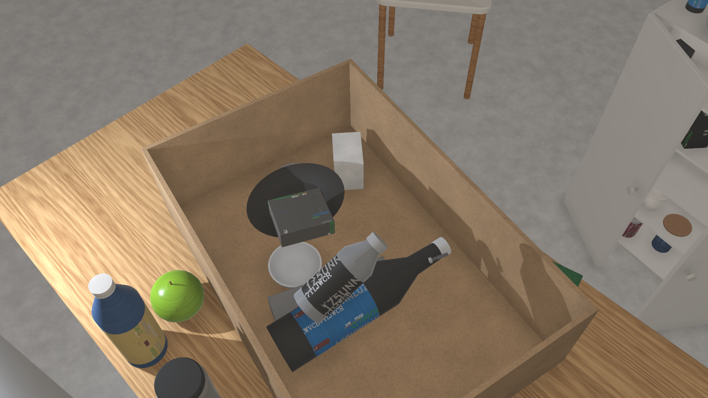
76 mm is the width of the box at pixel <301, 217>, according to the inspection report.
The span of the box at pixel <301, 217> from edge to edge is 76 mm.
